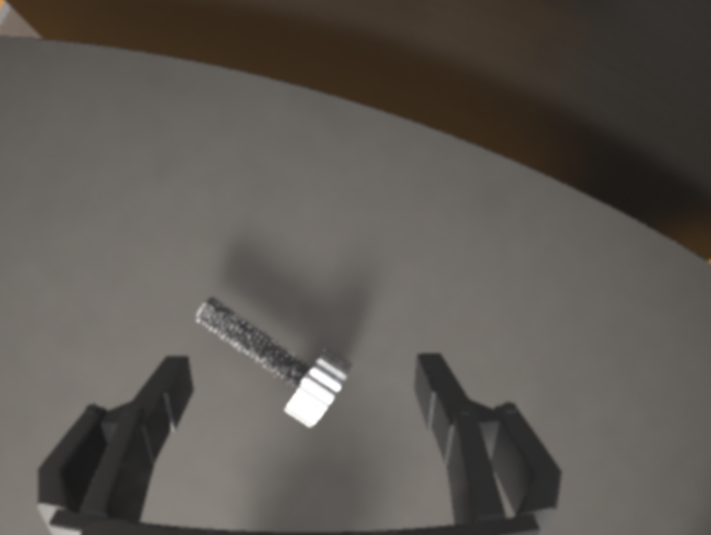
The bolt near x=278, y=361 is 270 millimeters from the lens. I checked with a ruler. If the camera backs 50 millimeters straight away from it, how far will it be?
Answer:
320 millimeters
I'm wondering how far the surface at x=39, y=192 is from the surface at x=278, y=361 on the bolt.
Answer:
About 249 millimeters
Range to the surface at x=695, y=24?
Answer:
About 226 millimeters
